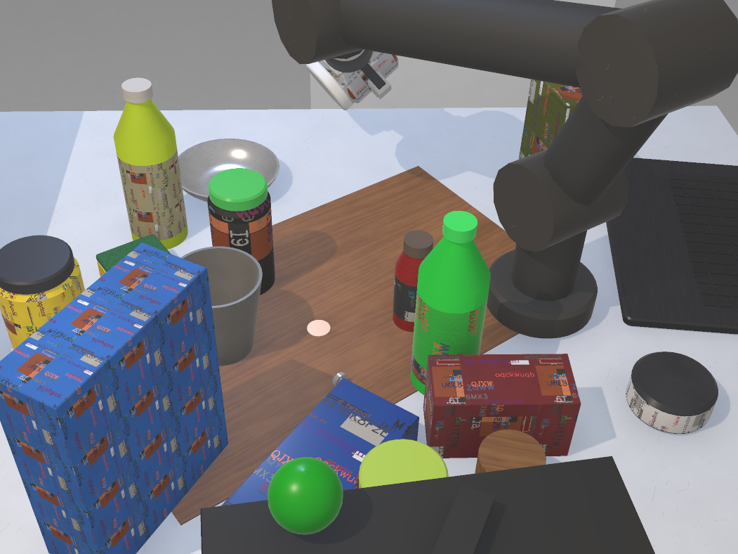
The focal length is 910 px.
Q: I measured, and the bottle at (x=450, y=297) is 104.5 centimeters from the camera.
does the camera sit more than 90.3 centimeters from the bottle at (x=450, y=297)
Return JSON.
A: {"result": true}
